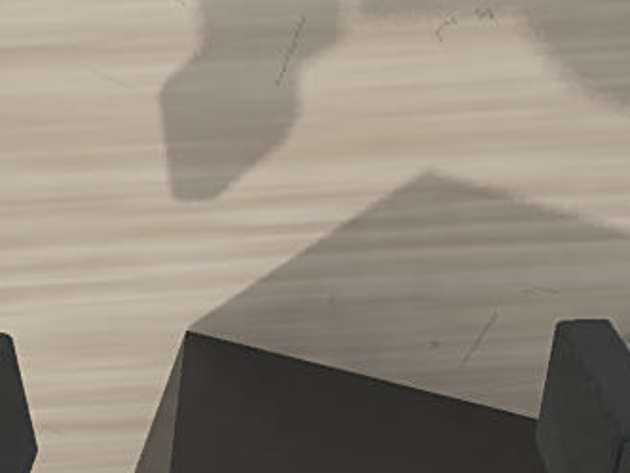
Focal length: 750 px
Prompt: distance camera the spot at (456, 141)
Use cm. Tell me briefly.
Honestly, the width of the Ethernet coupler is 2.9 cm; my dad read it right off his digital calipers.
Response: About 14.4 cm from the camera.

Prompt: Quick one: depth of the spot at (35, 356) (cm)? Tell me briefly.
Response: The depth is 16.3 cm.

